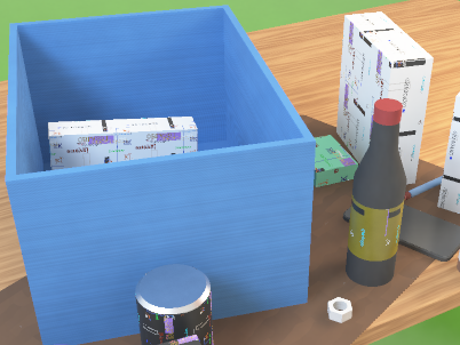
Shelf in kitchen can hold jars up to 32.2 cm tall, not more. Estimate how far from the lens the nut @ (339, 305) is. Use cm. Around 86.3 cm.
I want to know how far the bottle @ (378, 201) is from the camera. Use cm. Around 82.9 cm.
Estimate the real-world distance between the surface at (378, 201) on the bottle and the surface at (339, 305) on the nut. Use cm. Around 13.2 cm.
